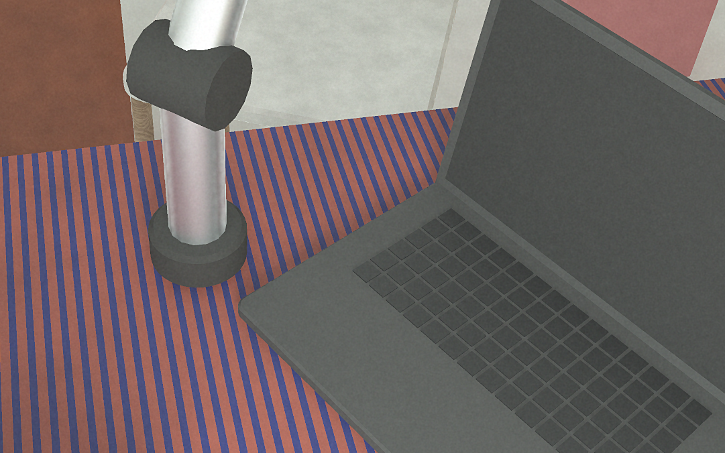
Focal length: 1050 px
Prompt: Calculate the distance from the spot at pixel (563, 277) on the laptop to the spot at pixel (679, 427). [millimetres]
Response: roughly 151 mm

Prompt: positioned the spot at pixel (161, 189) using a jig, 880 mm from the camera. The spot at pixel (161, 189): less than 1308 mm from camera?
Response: yes

